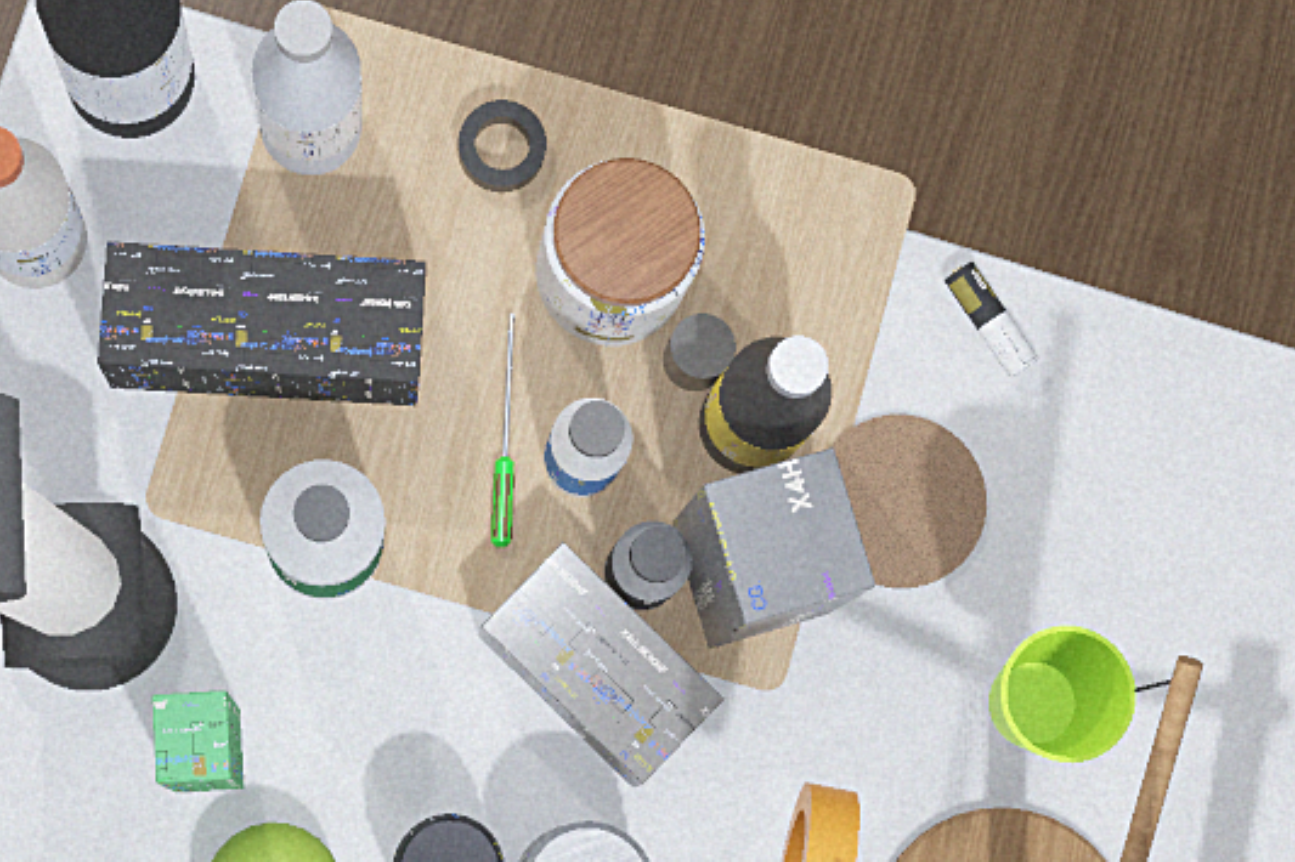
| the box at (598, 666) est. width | 0.07 meters. |
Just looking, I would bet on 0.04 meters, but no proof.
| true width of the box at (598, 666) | 0.07 meters. |
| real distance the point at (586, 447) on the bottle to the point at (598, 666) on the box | 0.13 meters. |
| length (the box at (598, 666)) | 0.12 meters. |
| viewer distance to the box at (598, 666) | 1.85 meters. |
